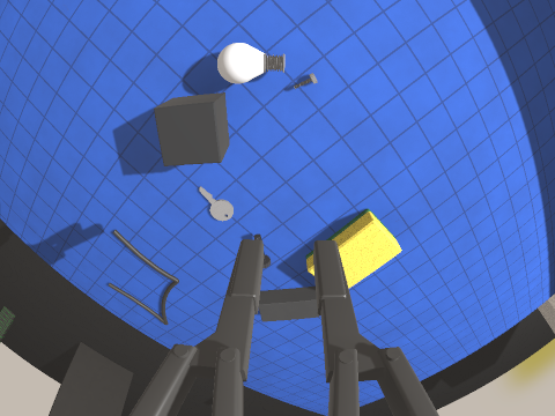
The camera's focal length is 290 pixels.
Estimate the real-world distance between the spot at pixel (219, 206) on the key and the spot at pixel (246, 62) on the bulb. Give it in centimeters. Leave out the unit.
15.4
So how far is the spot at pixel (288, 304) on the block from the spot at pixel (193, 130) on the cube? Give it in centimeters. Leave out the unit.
24.3
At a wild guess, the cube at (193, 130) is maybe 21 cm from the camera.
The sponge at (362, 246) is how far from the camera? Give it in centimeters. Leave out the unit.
30.5
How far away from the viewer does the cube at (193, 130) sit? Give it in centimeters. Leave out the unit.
21.6
